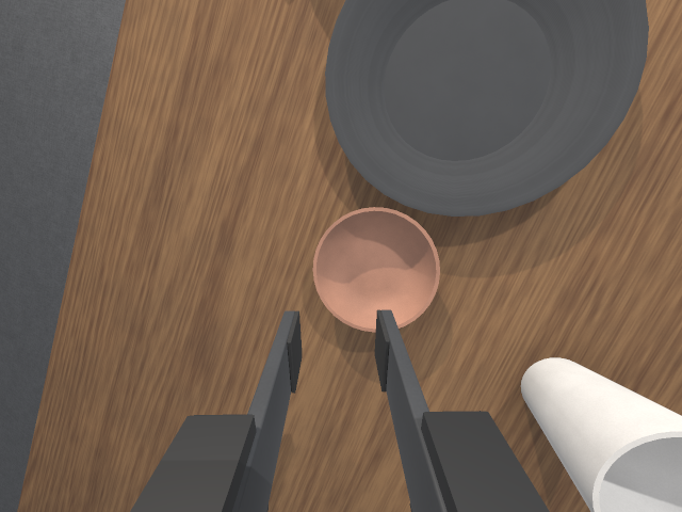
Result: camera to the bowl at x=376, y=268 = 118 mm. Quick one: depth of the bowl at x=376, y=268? It's 118 mm away.
